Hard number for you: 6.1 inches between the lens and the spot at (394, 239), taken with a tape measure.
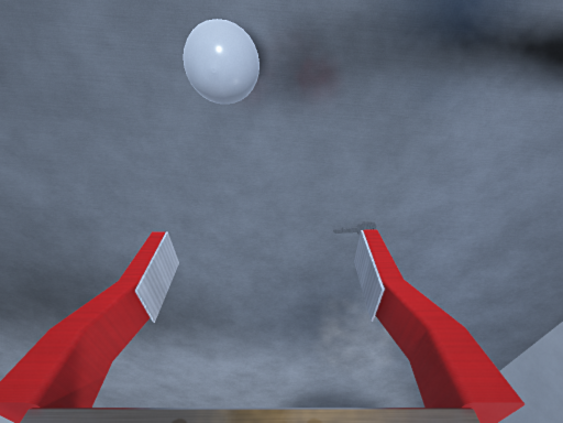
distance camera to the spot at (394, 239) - 6.1 inches
